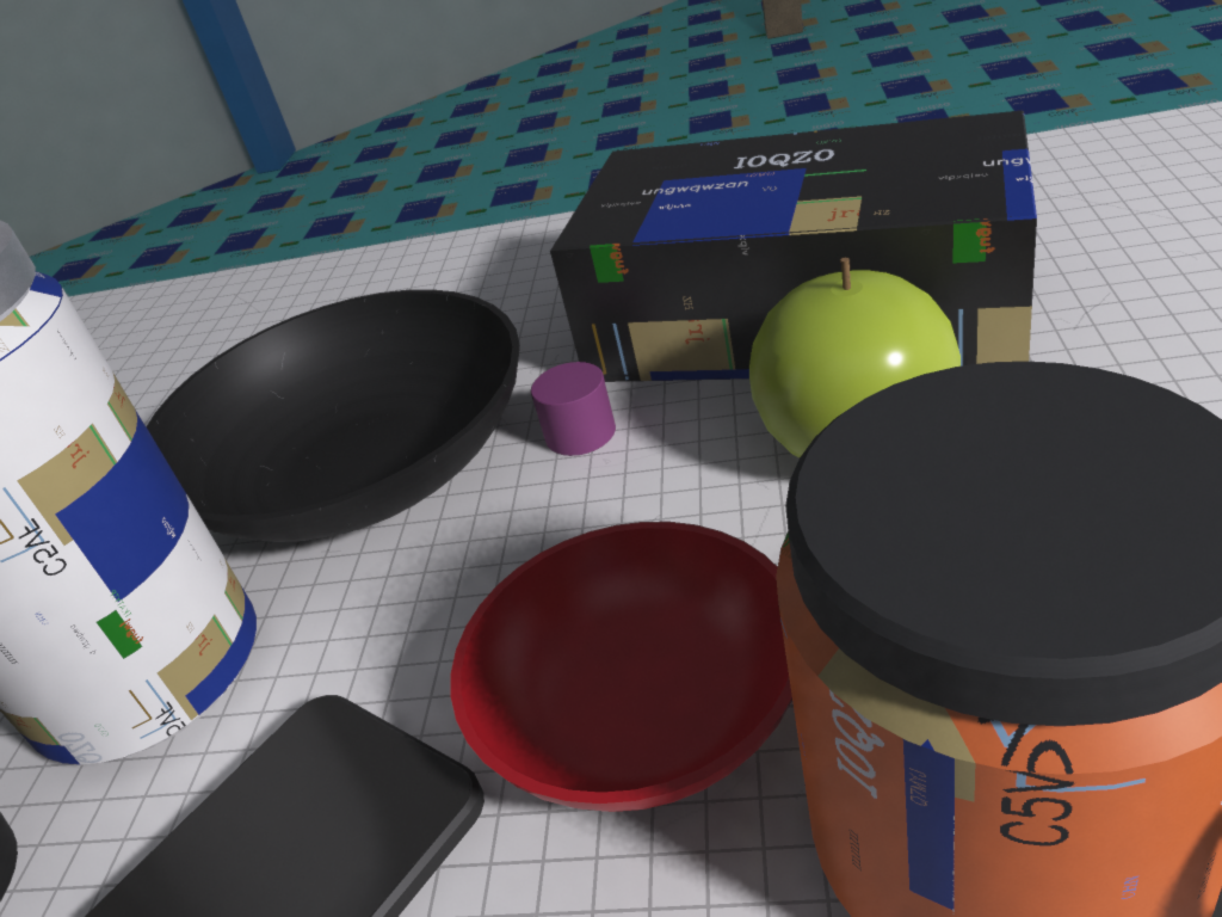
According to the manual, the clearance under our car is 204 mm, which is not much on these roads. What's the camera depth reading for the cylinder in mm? 372 mm
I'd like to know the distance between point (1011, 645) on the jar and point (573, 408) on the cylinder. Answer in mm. 241 mm
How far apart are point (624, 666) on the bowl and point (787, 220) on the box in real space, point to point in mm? 175 mm
